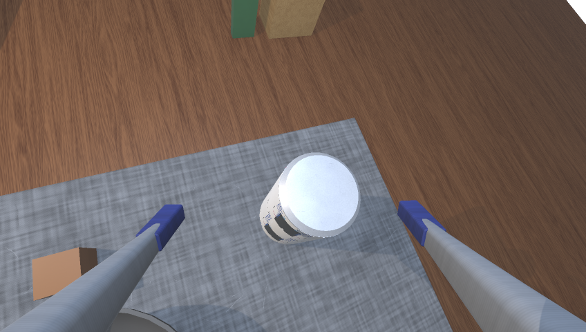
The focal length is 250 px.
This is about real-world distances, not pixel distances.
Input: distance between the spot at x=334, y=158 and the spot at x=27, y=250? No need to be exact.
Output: ~0.29 m
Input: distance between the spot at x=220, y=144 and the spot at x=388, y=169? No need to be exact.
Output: Estimated: 0.98 m.
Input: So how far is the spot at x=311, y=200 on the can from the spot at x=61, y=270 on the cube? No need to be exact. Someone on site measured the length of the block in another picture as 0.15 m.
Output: My estimate is 0.21 m.
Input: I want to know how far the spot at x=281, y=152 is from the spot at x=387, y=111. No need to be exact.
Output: About 1.51 m apart.
